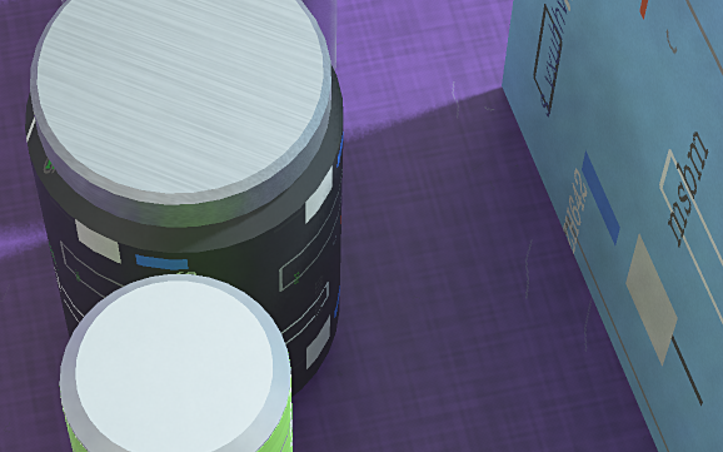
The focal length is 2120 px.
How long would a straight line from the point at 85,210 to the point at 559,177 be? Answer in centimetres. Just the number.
17.5
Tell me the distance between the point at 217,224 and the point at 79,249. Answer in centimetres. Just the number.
4.2
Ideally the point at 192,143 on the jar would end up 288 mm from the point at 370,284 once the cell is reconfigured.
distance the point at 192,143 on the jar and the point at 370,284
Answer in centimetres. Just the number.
14.3
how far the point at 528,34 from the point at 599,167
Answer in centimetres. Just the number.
5.6
